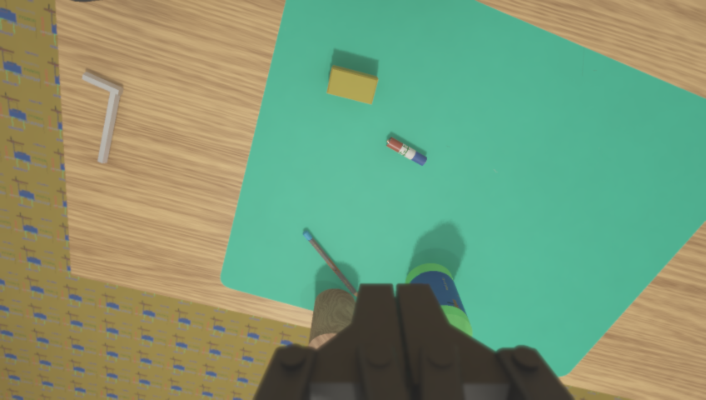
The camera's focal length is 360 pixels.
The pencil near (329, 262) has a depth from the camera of 428 millimetres.
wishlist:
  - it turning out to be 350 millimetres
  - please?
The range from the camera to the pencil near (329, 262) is 428 millimetres.
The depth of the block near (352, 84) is 324 millimetres.
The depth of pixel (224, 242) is 425 millimetres.
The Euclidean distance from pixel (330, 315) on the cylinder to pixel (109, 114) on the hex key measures 309 millimetres.
